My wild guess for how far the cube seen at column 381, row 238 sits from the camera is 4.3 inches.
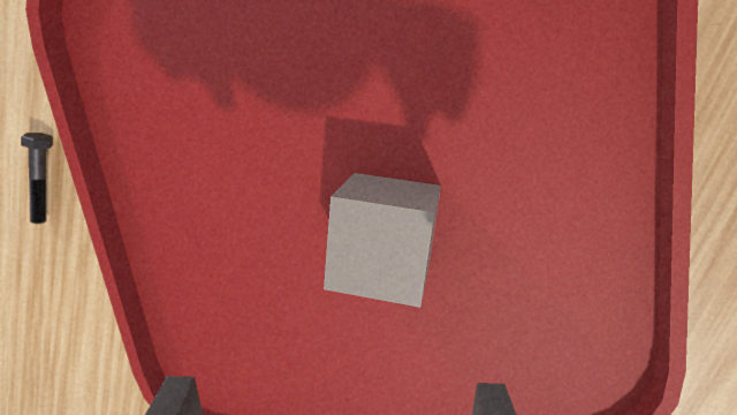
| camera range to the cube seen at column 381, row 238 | 7.5 inches |
